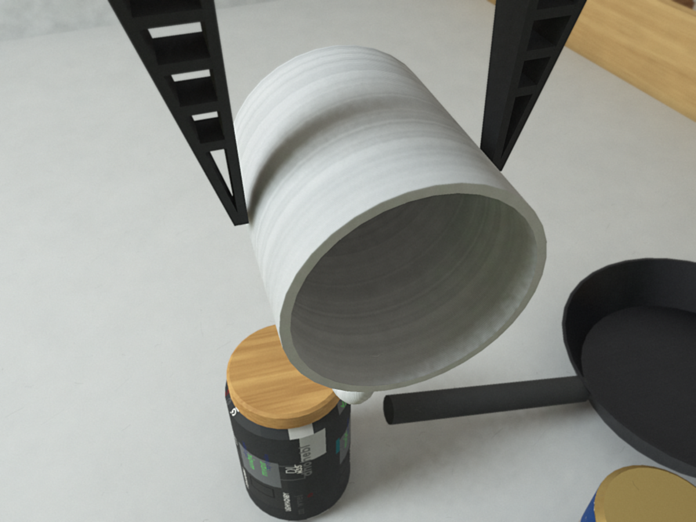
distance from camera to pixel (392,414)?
442 mm.
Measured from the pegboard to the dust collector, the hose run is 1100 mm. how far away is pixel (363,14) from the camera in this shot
1205 mm.
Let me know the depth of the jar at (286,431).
373 mm.
